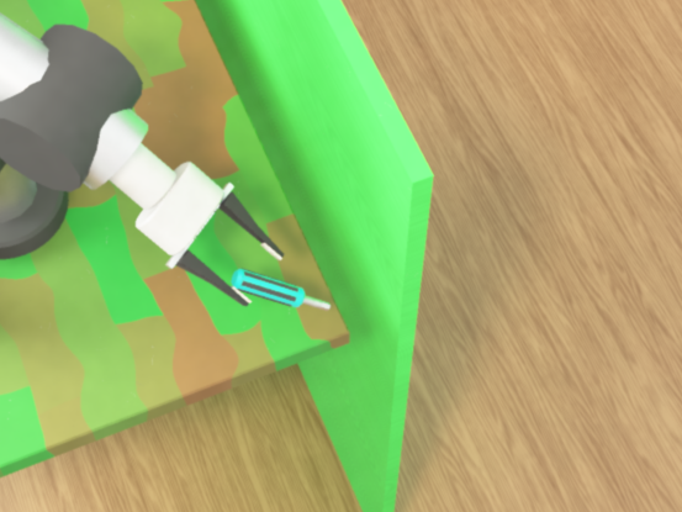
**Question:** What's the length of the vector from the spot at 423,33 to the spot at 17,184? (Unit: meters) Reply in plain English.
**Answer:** From the spot at 423,33 to the spot at 17,184 it is 1.5 meters.

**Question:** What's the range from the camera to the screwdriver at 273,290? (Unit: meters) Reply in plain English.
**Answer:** The screwdriver at 273,290 has a depth from the camera of 1.29 meters.

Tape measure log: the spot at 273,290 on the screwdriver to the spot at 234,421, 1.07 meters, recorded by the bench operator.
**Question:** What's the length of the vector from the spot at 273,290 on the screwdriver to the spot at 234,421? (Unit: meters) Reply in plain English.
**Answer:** The distance from the spot at 273,290 on the screwdriver to the spot at 234,421 is 1.07 meters.

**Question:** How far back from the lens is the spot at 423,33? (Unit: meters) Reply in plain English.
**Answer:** The camera sees the spot at 423,33 at a depth of 2.73 meters.

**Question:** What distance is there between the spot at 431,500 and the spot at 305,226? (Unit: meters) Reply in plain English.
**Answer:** Measured point to point, the spot at 431,500 and the spot at 305,226 are 0.71 meters apart.

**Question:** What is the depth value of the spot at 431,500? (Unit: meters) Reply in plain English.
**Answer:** The range from the camera to the spot at 431,500 is 2.26 meters.

